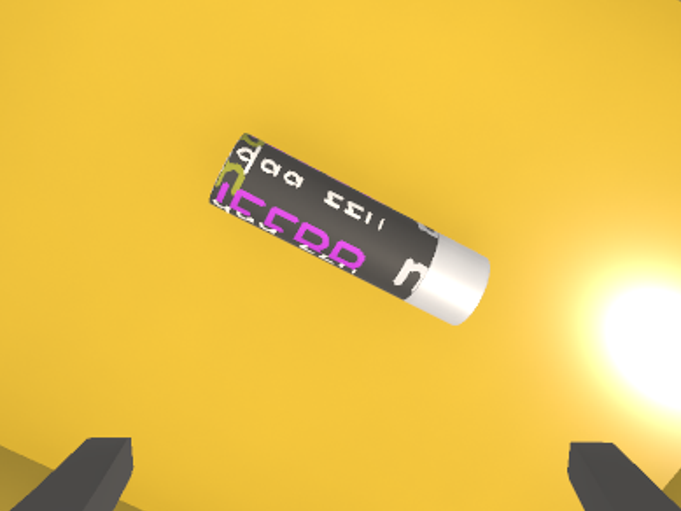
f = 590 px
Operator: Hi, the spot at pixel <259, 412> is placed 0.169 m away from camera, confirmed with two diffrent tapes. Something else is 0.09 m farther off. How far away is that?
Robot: 0.259 m.
